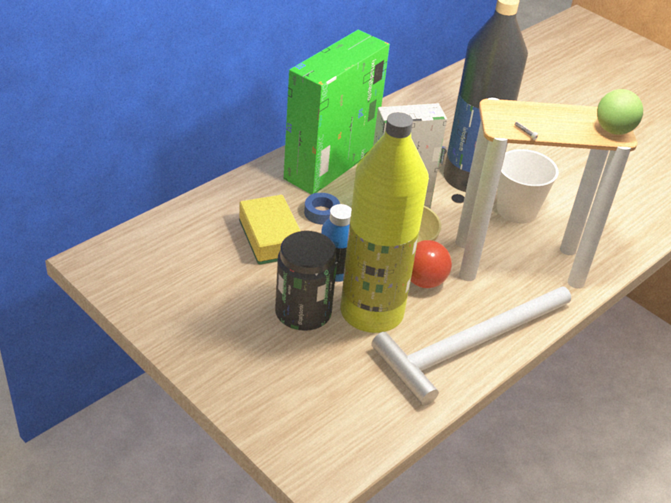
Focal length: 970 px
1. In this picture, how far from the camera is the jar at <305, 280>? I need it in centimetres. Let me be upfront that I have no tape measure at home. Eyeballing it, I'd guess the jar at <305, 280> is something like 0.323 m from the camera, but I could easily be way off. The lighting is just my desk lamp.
121.5
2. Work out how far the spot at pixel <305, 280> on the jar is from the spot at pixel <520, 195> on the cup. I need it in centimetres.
40
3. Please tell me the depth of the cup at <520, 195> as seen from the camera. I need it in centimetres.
143.8
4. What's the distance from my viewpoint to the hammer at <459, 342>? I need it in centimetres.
125.6
